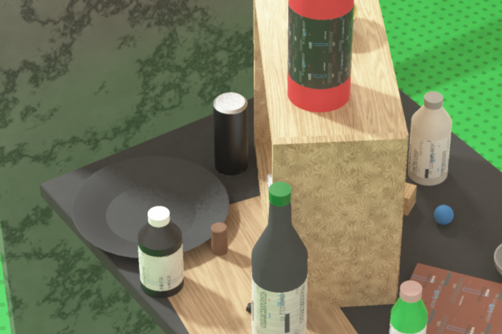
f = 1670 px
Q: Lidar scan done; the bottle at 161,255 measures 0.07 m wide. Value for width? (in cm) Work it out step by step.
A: Actual span ≈ 7.0 cm (as stated)
So the width is 7.0 cm.
